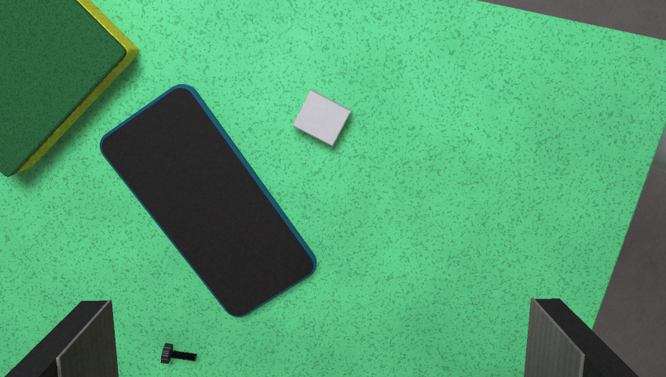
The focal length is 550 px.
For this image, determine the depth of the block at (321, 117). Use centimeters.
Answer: 35.6 centimeters
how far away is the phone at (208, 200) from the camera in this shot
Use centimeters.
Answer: 37.8 centimeters
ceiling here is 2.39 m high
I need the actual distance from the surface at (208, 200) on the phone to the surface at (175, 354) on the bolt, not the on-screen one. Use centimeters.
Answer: 12.2 centimeters
